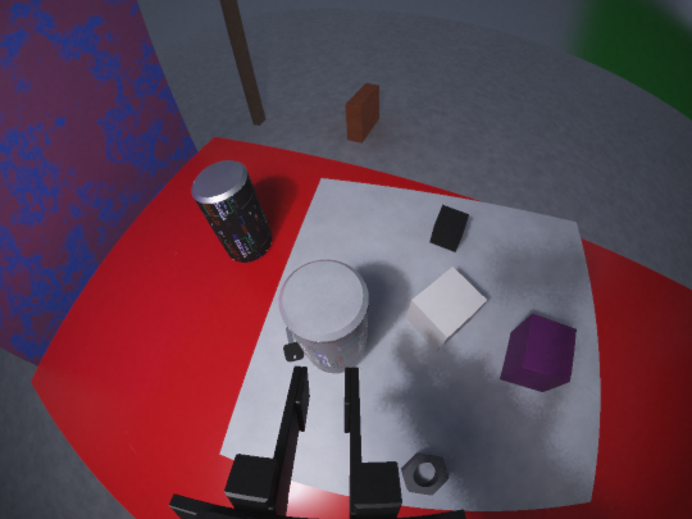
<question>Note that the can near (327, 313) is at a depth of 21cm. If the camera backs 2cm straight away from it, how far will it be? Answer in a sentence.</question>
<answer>That comes to 23cm.</answer>
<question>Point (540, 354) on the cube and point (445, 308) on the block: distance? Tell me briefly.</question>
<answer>Straight line: 10.6cm.</answer>
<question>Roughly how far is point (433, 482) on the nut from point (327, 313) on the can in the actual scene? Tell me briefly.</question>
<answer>Straight line: 19.3cm.</answer>
